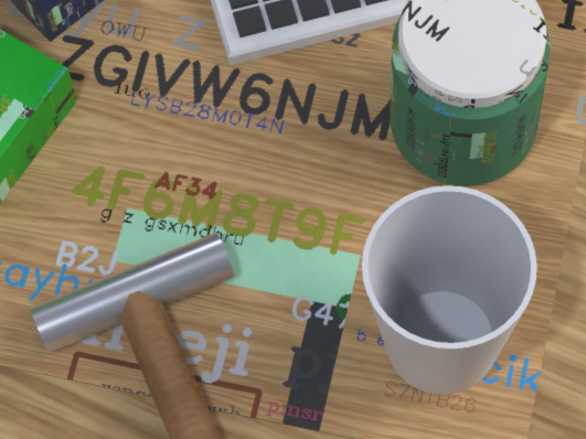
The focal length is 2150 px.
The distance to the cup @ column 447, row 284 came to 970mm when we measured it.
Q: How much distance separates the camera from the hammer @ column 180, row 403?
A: 942mm.
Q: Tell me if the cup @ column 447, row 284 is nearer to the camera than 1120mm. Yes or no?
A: Yes.
